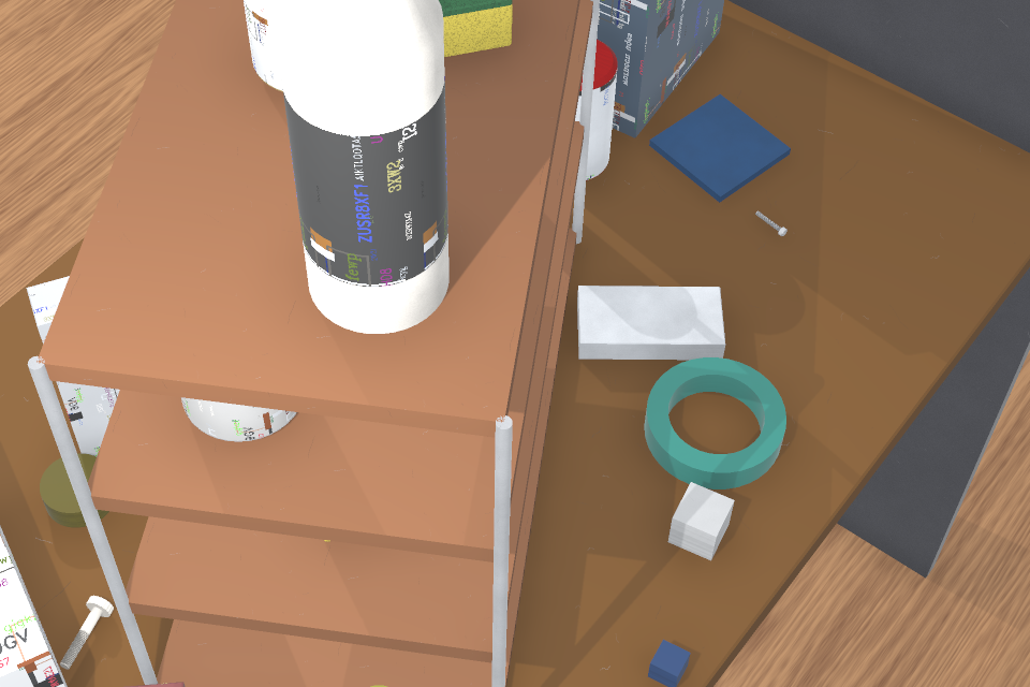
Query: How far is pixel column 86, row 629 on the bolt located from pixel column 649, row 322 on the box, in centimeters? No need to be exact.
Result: My estimate is 50 cm.
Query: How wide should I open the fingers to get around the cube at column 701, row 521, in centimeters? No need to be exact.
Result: Looks like 4 cm.
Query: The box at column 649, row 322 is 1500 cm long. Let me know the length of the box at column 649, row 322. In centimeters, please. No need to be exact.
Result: It looks closer to 12 cm, so I'd double-check that 1500 cm.
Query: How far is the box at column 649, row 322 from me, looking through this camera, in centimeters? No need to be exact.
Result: Depth: 138 cm.
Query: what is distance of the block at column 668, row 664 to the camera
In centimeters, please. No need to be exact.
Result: The block at column 668, row 664 sits about 120 cm away.
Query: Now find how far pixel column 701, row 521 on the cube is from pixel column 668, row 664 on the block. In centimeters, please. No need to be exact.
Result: Roughly 11 cm.
